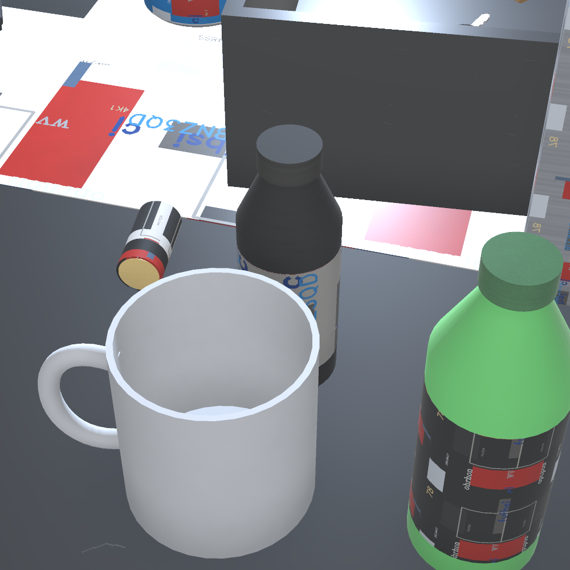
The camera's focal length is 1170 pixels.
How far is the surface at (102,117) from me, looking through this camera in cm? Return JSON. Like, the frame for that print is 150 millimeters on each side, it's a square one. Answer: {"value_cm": 78.5}
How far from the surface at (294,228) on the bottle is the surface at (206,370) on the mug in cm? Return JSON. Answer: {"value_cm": 8.9}
